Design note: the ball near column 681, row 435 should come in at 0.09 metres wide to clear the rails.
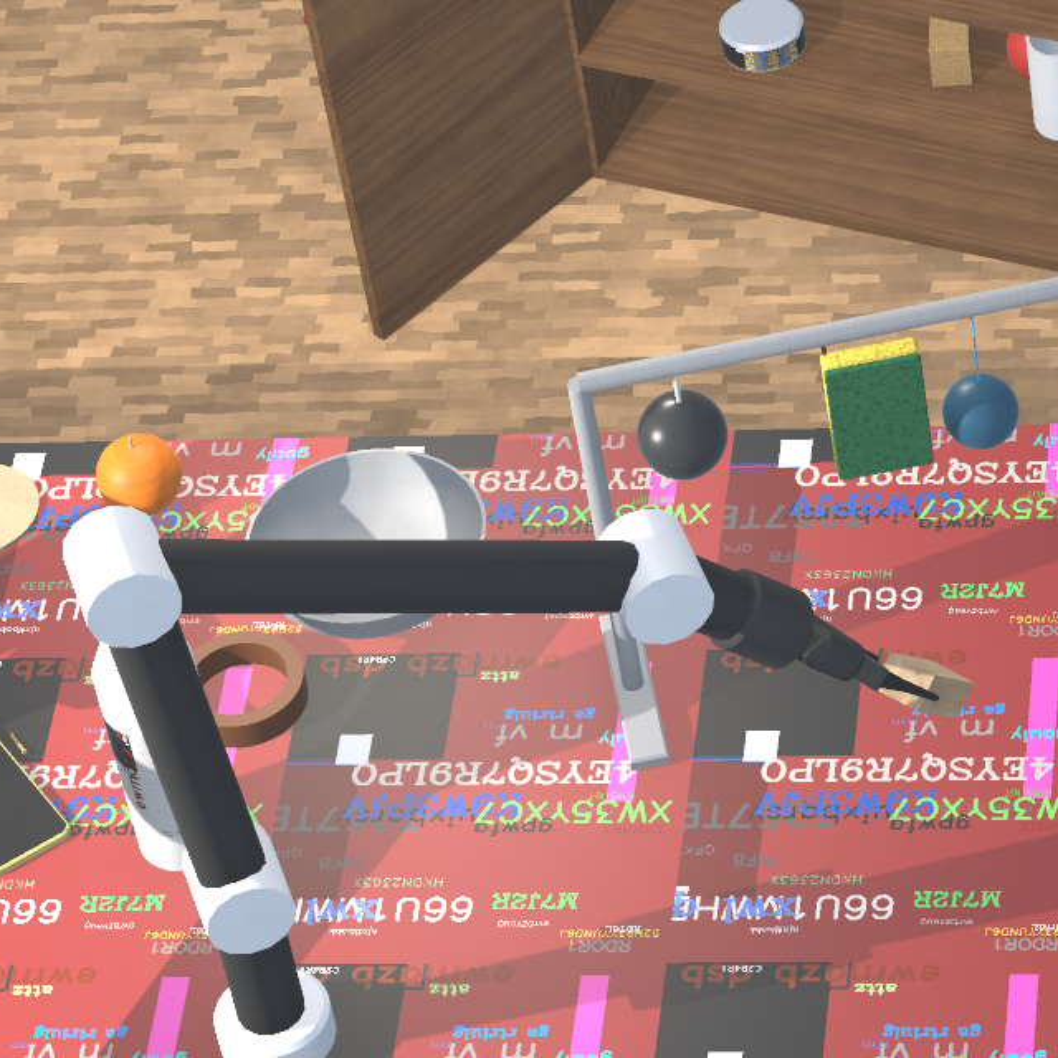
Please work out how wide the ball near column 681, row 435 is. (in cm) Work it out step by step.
Depth ≈ 416.1 cm
Endpoints: (650, 403), (714, 466)
Size in the image = √((714 − 650)² + (466 − 403)²) = 90 px
Focal length ≈ 5710 px
Real size = depth × size in the image ÷ focal length = 416.1 × 90 ÷ 5710 = 6.6 cm
